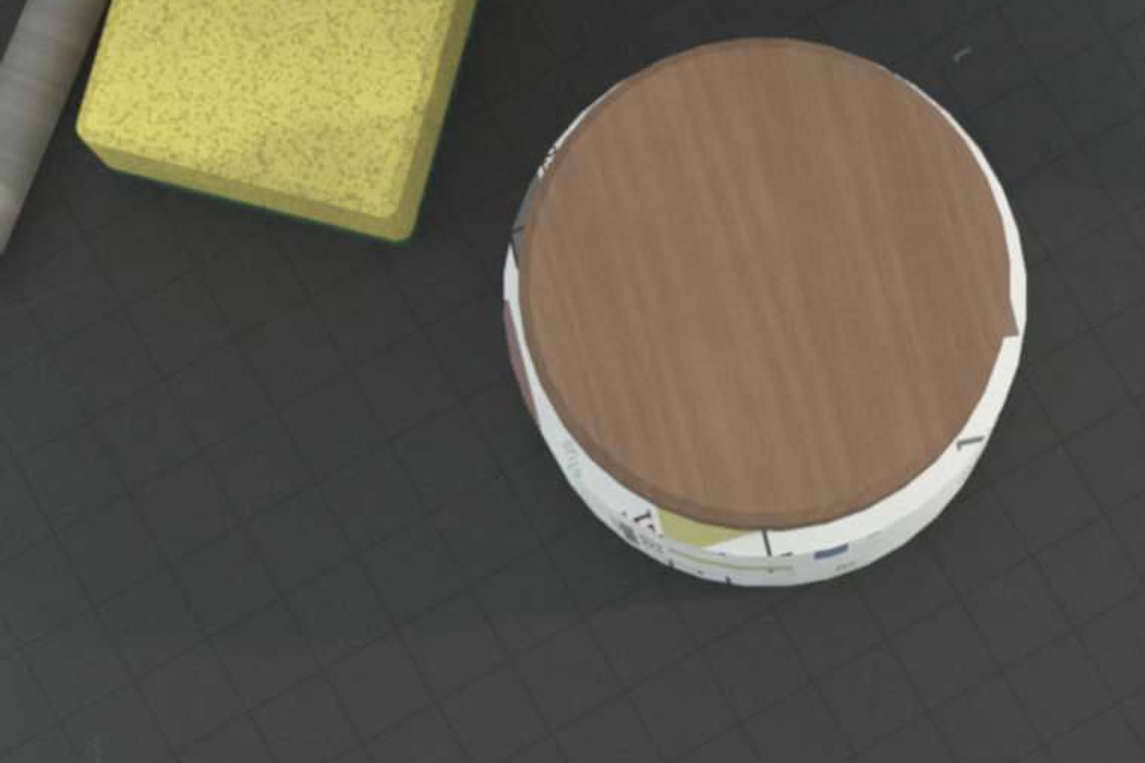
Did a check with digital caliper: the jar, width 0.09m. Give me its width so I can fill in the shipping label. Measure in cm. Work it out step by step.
Physical size = 9.0 cm (from the question)
Answer: 9.0 cm
